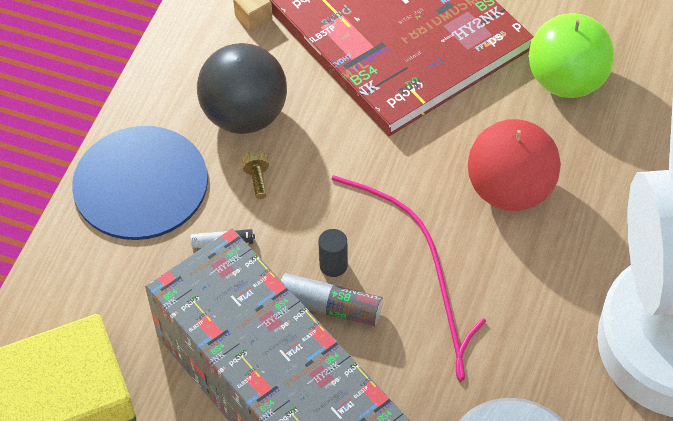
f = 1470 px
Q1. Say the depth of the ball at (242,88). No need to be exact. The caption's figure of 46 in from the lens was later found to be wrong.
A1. Around 41 in.

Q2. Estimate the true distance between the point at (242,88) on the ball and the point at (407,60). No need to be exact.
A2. Around 6 in, point to point.

